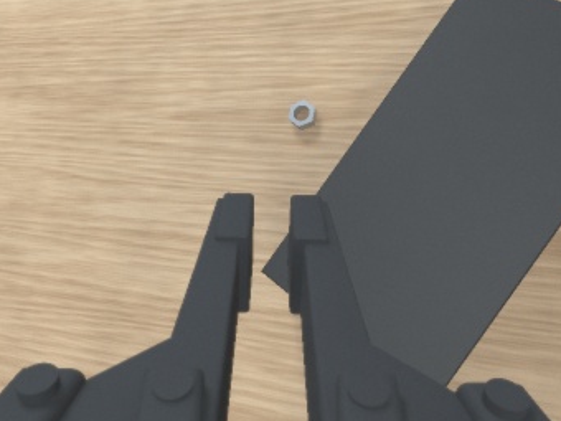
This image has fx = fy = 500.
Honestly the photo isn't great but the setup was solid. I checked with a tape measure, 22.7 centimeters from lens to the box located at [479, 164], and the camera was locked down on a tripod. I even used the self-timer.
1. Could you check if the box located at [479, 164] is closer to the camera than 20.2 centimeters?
no
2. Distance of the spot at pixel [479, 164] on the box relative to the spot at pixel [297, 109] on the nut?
11.5 centimeters
